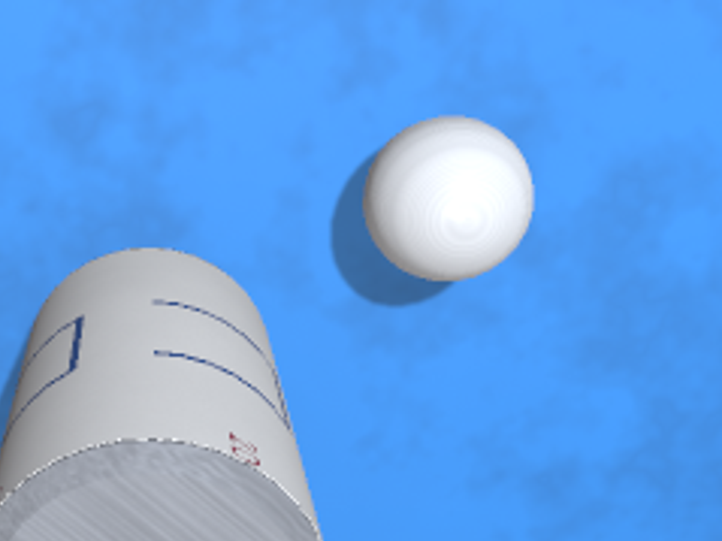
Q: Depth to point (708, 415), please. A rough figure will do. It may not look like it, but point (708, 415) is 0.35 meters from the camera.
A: 0.35 meters.
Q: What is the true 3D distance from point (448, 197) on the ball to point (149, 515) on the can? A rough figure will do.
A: About 0.11 meters.
